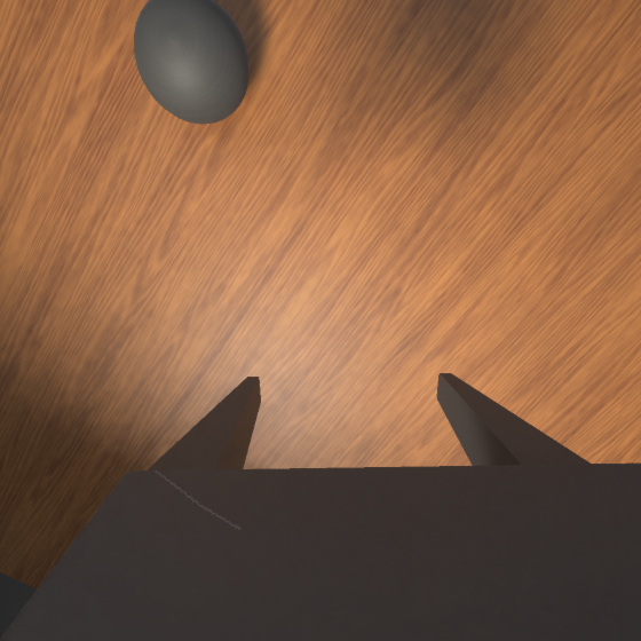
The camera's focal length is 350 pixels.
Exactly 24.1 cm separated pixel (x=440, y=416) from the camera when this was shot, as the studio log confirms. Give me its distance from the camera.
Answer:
24.1 cm
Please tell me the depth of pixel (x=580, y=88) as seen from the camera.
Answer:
18.5 cm
